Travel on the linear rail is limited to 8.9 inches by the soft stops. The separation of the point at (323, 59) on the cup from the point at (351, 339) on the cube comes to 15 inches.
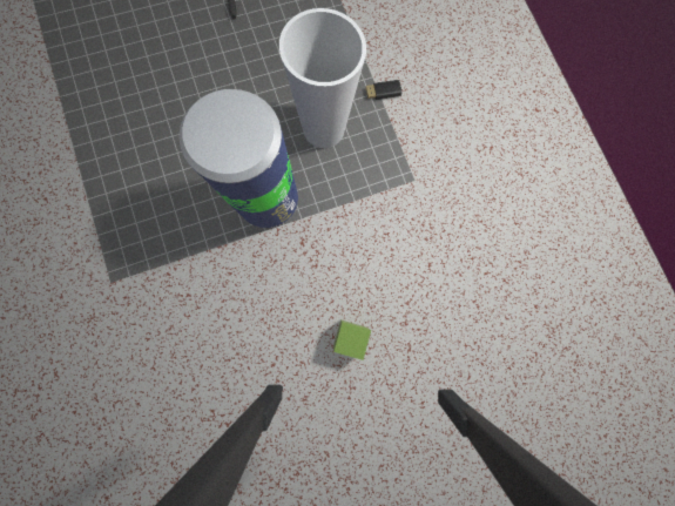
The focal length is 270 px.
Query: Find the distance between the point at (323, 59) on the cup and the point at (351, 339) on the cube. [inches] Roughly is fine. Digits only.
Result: 15
